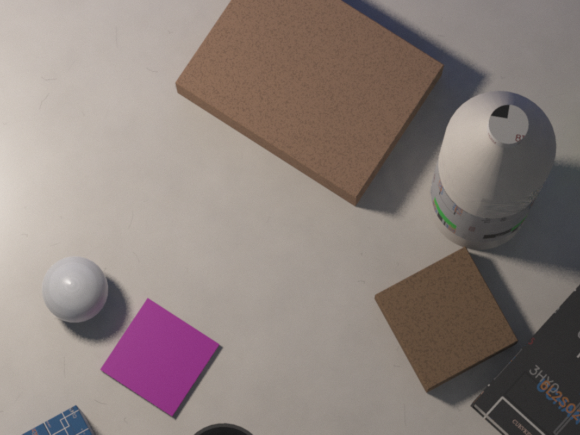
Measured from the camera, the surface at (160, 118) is 2.1 meters away.
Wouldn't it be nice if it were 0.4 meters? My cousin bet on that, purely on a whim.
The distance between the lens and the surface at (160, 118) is 2.1 meters.
